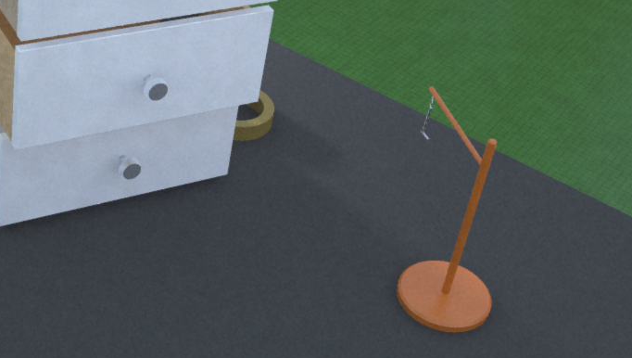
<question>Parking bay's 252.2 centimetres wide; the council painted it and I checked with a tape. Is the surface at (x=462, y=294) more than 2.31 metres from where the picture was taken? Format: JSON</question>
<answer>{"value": false}</answer>
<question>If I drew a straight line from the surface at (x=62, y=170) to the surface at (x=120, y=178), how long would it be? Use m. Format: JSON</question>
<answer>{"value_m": 0.08}</answer>
